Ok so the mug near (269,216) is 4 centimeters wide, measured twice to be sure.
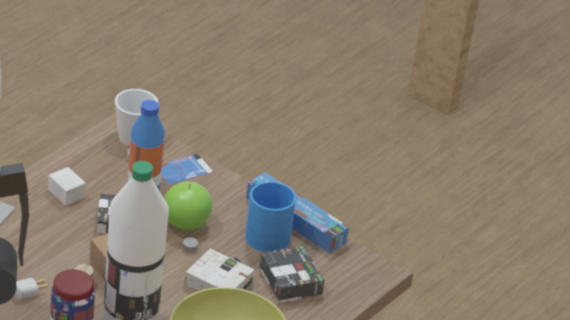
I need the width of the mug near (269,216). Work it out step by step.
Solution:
Actual size: about 4.0 cm (your figure)
There's nothing to calculate: the width is 4.0 cm.
